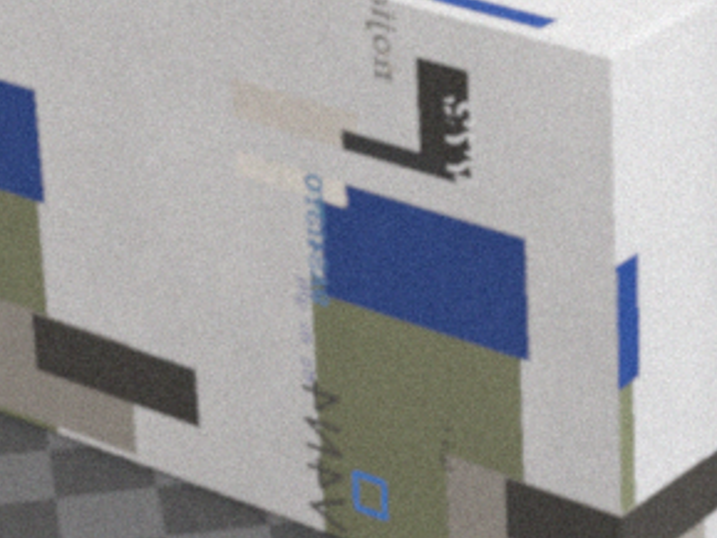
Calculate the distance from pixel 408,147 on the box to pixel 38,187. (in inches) 2.7
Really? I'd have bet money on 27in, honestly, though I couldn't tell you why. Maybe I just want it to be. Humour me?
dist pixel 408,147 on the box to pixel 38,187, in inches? 2.7
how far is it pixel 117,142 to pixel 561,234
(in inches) 2.8
